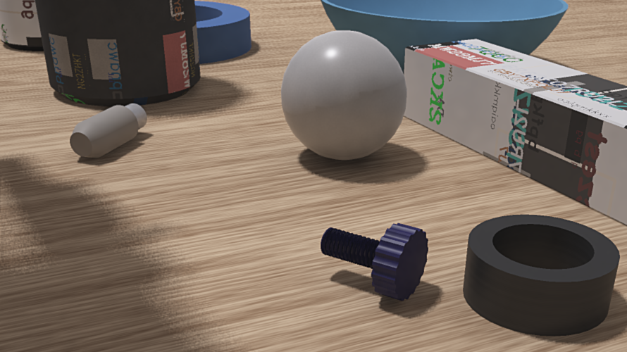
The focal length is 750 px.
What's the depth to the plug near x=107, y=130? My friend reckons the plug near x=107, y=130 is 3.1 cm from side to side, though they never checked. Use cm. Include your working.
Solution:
Real size ≈ 1.7 cm
Opposite edges: (100, 113), (116, 146)
Size in pixels = √((116 − 100)² + (146 − 113)²) = 37 px
Depth = focal length × real size / size in pixels = 750 × 1.7 / 37 = 34.5 cm
